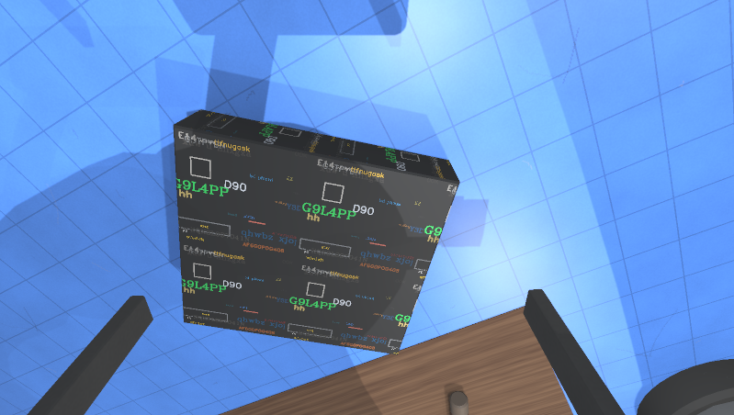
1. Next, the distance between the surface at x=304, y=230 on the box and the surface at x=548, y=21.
127 millimeters
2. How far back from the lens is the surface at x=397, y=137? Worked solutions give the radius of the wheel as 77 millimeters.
157 millimeters
